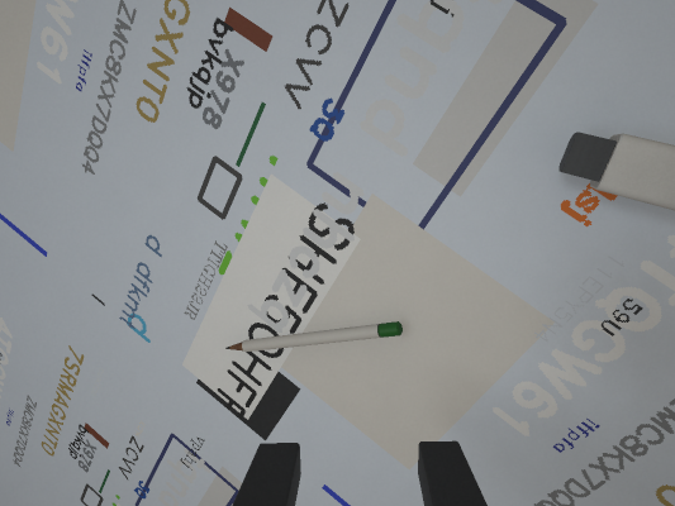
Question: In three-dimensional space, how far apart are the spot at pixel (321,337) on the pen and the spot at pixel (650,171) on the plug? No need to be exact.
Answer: 17cm

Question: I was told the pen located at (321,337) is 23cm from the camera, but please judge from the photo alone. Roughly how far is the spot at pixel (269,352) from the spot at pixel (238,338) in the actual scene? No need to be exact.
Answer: 2cm

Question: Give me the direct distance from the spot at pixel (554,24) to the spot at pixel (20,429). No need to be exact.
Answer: 52cm

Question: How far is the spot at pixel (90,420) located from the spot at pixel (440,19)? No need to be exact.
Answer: 39cm

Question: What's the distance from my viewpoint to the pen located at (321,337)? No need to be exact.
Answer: 22cm

